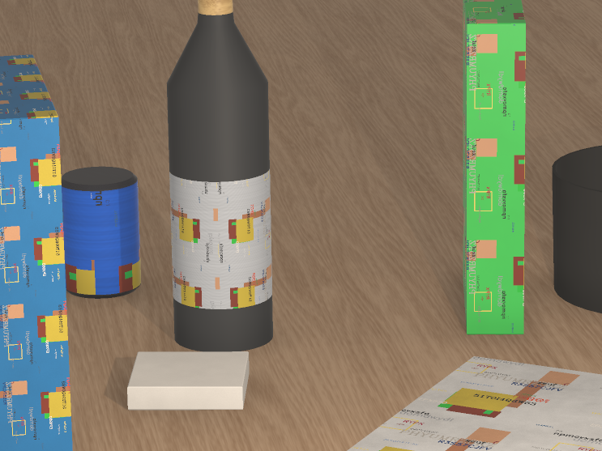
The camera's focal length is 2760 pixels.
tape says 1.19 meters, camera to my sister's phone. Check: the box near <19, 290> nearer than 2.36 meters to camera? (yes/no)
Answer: yes
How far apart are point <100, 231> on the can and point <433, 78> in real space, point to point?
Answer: ~0.95 meters
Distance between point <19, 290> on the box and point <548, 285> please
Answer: ~0.75 meters
